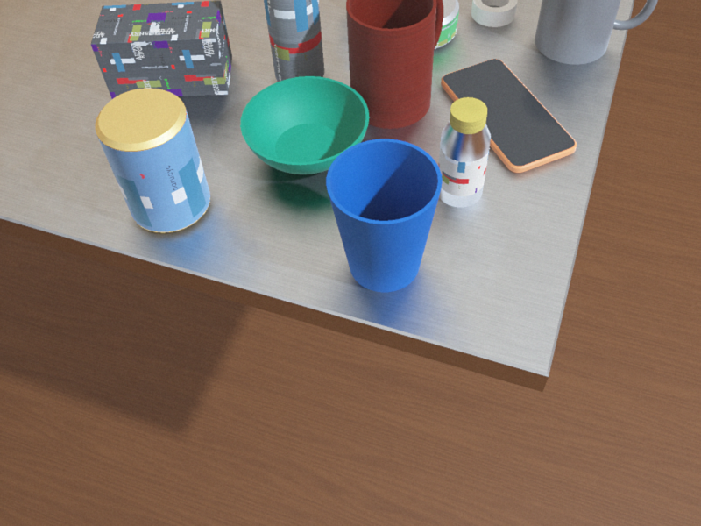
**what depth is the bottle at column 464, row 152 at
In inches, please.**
24 in

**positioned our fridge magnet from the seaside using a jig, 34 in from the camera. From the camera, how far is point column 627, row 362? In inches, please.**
50.8 in

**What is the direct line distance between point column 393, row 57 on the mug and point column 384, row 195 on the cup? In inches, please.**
5.5 in

